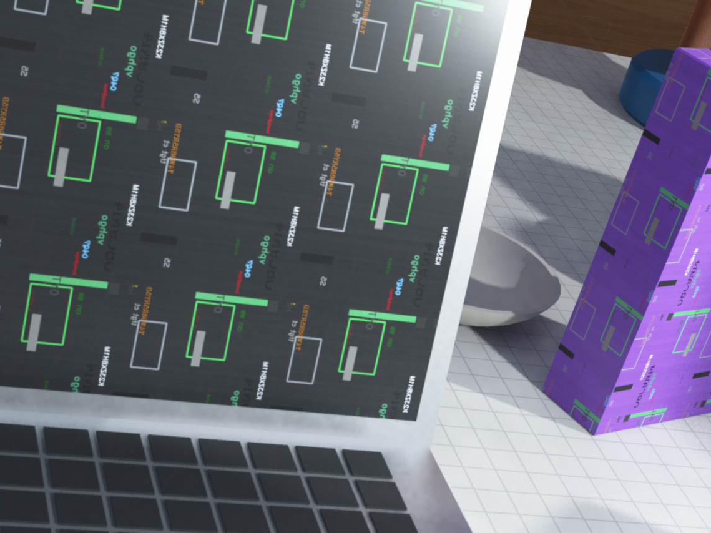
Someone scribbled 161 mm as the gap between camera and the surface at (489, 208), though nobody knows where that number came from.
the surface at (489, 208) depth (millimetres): 875
